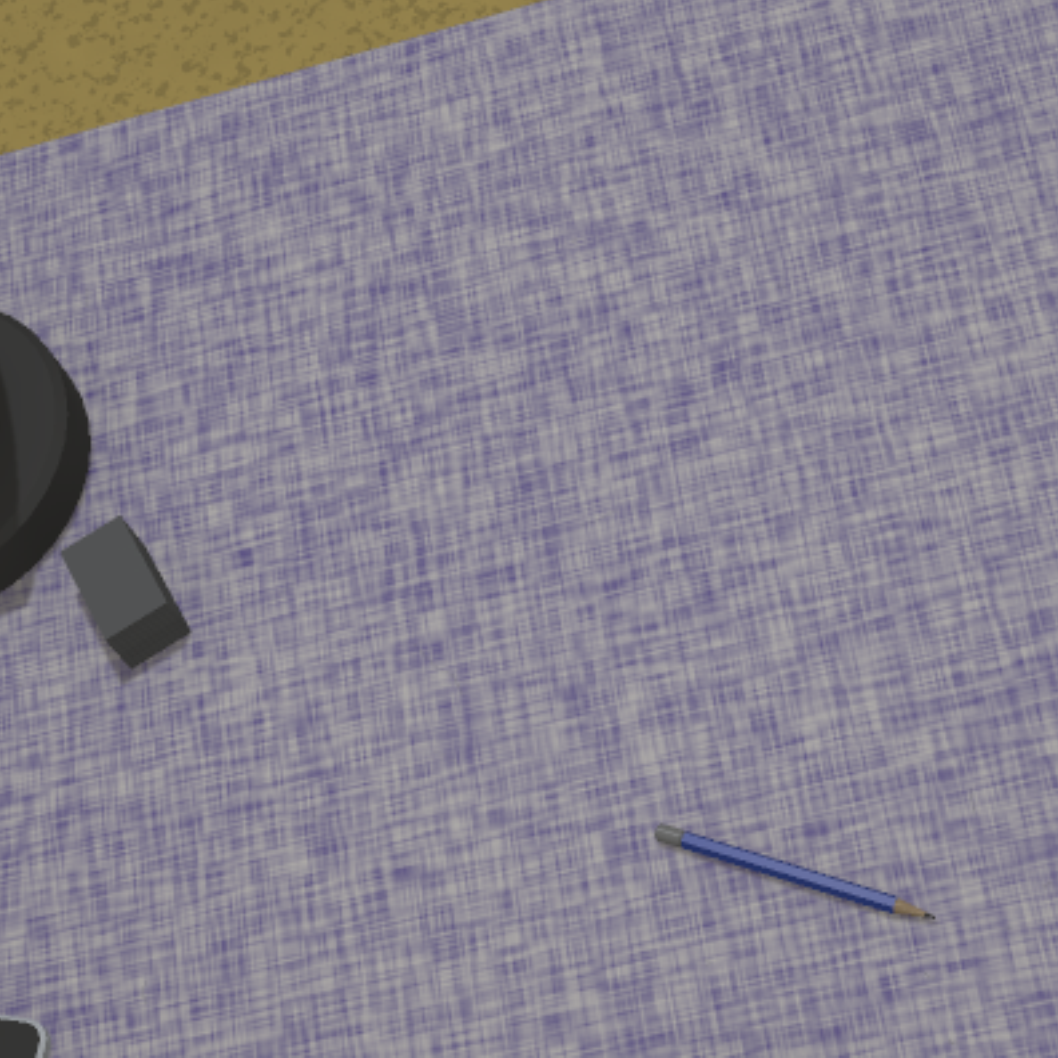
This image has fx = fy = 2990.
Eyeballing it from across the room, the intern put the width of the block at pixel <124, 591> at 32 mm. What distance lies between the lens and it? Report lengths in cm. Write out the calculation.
Actual size ≈ 3.1 cm
Opposite edges: (92, 610), (158, 574)
Size in pixels = √((158 - 92)² + (610 - 574)²) = 75 px
Depth = focal length · actual size / size in pixels = 2990 · 3.1 / 75 = 123.6 cm
